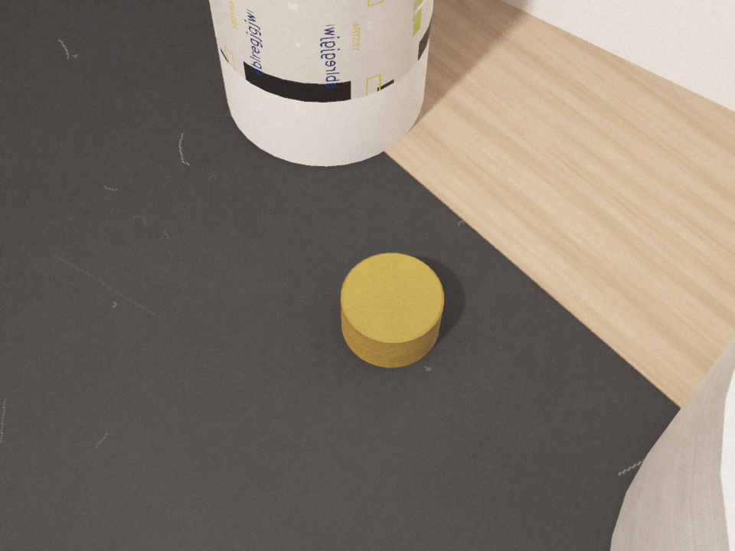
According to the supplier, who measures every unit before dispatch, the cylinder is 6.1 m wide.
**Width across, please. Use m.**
Roughly 0.04 m. The 6.1 m figure must have the wrong number or unit.

